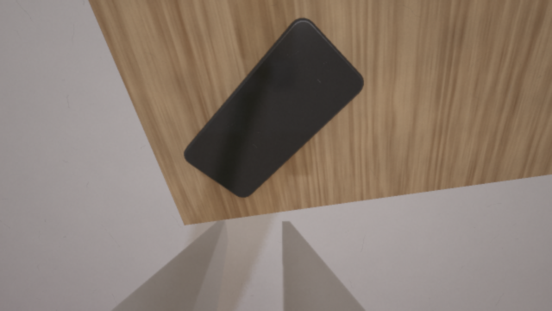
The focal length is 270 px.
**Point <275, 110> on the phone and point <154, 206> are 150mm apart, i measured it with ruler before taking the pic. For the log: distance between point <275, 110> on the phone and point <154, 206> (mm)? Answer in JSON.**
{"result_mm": 150}

